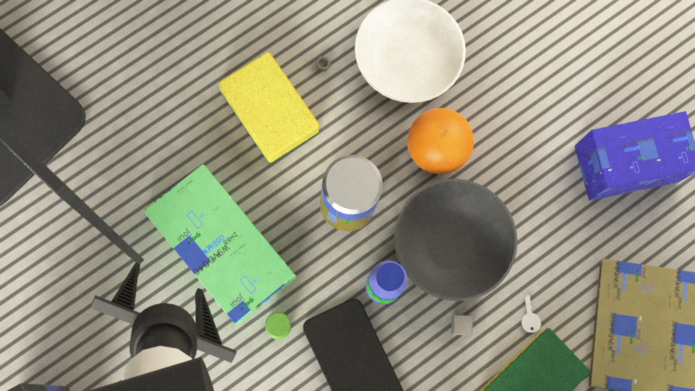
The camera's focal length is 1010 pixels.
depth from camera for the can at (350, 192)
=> 1099 millimeters.
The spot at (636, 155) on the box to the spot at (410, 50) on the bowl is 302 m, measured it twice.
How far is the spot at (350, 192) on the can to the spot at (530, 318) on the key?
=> 279 millimeters.
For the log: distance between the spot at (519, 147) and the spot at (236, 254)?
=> 370 millimeters.
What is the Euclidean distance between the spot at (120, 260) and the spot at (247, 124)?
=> 219 millimeters.
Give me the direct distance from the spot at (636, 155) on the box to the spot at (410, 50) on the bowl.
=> About 302 millimeters, going by the photo. Is 302 m a typo?
